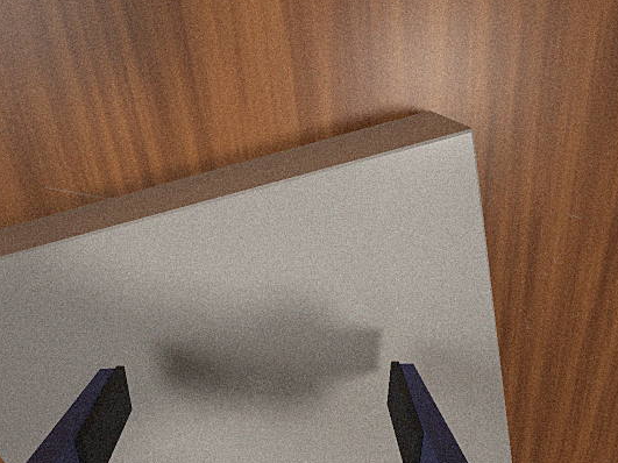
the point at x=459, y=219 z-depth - 13.4 cm
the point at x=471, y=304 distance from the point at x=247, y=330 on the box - 7.2 cm
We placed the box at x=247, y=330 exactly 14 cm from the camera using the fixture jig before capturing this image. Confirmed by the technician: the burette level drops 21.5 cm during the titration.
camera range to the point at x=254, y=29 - 14.6 cm
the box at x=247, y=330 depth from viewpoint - 14 cm
